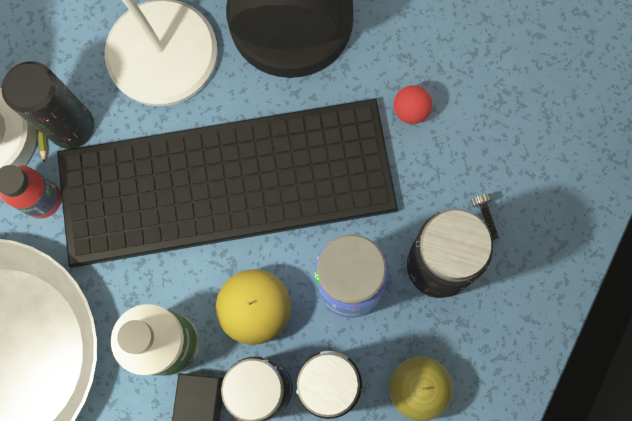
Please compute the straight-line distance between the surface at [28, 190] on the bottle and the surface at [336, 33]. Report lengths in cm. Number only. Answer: 36.7
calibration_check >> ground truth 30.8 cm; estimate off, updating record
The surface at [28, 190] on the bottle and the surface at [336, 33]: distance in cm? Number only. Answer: 30.8
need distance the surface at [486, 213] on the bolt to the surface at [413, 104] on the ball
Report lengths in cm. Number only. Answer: 11.9
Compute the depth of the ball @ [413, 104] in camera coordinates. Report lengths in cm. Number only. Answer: 74.5
